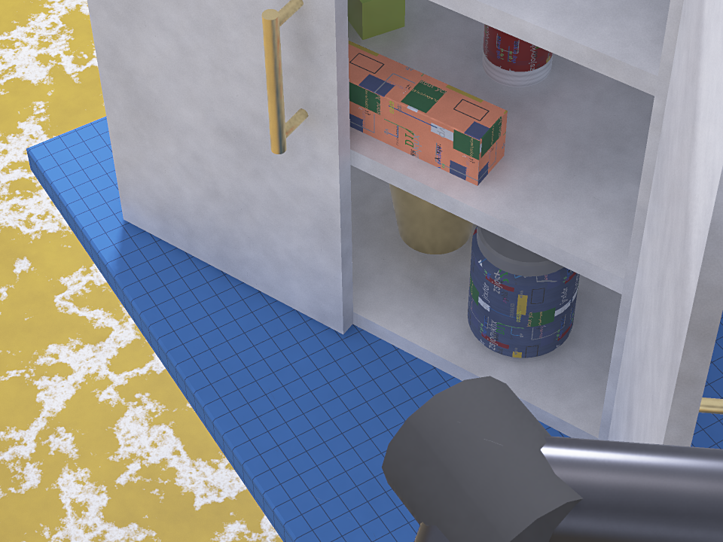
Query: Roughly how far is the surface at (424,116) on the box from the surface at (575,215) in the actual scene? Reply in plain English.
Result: Straight-line distance, the surface at (424,116) on the box to the surface at (575,215): 12.3 centimetres.
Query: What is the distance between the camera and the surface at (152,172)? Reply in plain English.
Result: Relative to the camera, the surface at (152,172) sits at a depth of 134.2 centimetres.
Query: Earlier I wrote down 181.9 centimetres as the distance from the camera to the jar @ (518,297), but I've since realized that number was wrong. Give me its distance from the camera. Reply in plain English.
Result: The camera sees the jar @ (518,297) at a depth of 124.1 centimetres.
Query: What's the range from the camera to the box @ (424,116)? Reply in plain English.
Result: The box @ (424,116) has a depth from the camera of 115.7 centimetres.
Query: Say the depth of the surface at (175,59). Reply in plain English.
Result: Seen from the camera, the surface at (175,59) lies at a depth of 122.4 centimetres.
